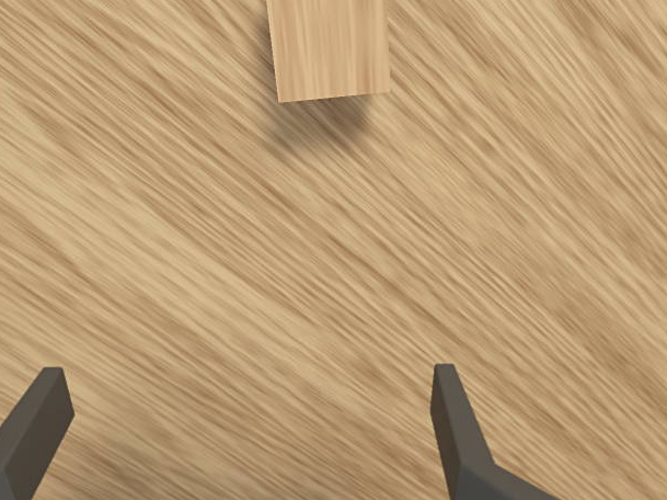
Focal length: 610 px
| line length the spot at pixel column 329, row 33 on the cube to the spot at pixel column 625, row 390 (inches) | 7.9 |
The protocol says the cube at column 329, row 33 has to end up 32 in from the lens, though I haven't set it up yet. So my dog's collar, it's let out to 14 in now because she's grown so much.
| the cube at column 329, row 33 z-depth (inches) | 6.4 |
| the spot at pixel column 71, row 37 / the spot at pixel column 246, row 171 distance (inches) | 2.7 |
